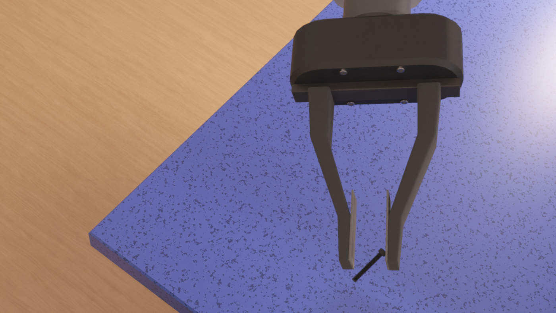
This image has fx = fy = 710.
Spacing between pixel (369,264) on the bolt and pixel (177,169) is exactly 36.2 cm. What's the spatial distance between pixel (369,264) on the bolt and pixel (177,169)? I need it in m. 0.362 metres
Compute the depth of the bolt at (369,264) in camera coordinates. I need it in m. 0.351 metres
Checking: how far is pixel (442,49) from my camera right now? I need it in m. 0.374 metres
